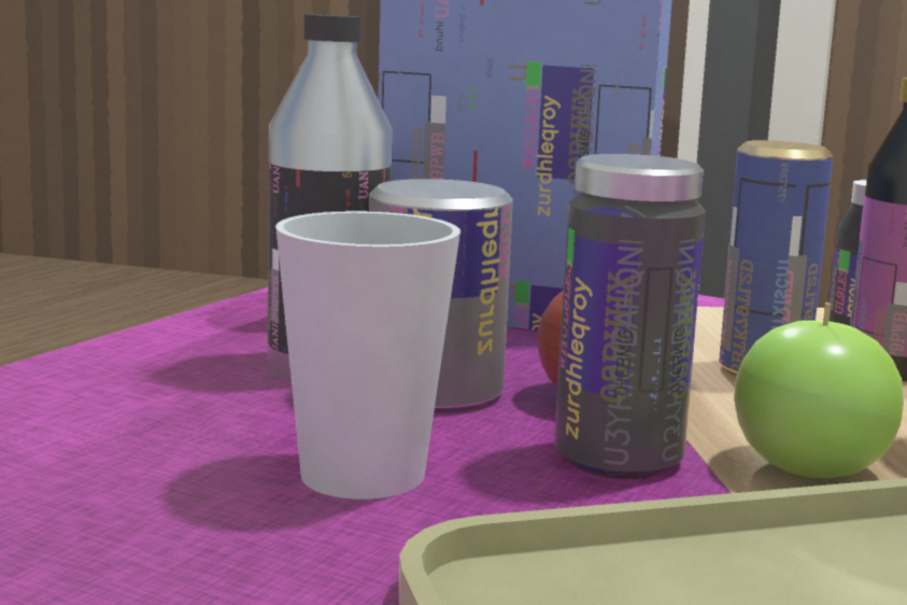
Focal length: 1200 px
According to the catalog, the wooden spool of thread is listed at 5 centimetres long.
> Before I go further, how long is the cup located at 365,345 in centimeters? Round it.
13 centimetres
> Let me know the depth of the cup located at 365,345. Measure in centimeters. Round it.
48 centimetres
